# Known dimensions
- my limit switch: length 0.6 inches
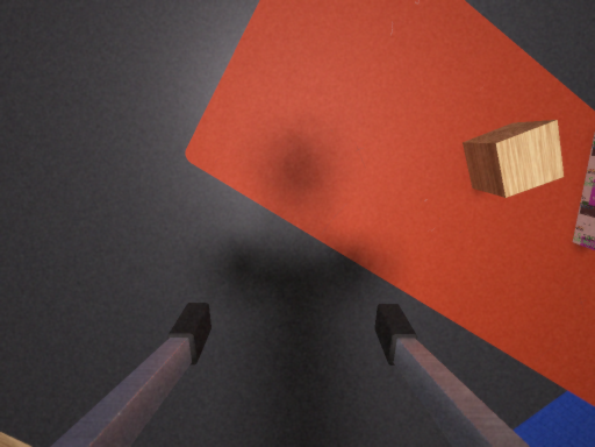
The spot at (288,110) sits 9.5 inches from the camera.
